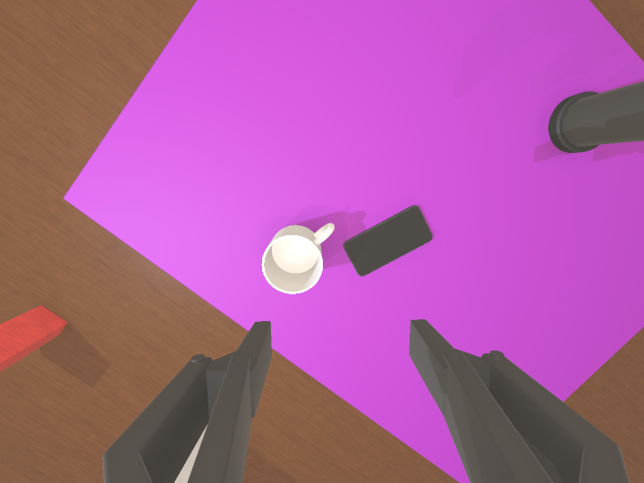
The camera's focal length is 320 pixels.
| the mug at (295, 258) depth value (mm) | 540 |
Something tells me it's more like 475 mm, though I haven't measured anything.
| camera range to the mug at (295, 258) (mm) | 540 |
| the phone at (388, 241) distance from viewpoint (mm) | 534 |
